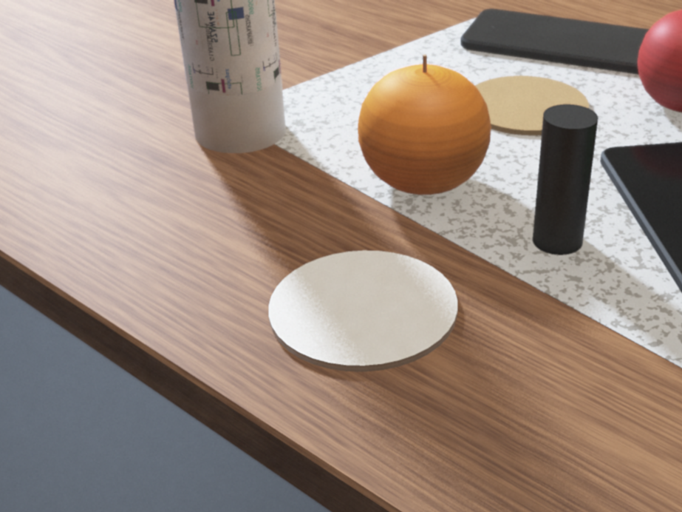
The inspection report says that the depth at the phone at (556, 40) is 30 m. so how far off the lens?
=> I think there's been a mix-up: it looks like 29.7 inches, not 30 m.
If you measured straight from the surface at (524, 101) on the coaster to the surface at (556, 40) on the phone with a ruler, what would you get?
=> 4.2 inches.
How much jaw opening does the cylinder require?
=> 1.1 inches.
